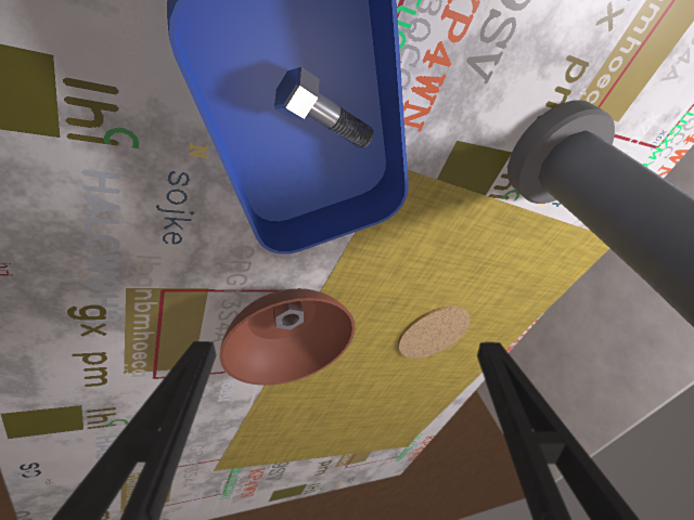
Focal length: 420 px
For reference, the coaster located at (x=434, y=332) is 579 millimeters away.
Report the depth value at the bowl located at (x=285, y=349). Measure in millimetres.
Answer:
481 millimeters
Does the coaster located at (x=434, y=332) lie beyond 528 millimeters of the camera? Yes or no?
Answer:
yes
